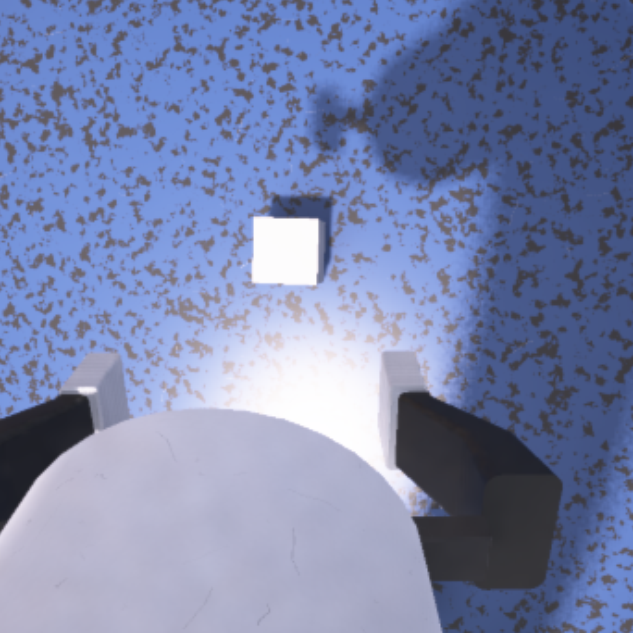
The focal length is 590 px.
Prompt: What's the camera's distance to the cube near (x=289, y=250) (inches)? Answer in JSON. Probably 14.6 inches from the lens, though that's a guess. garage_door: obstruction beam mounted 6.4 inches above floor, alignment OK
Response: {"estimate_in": 14}

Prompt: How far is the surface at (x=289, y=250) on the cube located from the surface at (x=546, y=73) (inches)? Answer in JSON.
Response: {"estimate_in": 7.7}

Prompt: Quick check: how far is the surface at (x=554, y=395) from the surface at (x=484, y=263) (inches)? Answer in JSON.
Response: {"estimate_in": 3.8}

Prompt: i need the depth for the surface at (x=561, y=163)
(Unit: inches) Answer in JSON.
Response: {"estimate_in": 14.5}

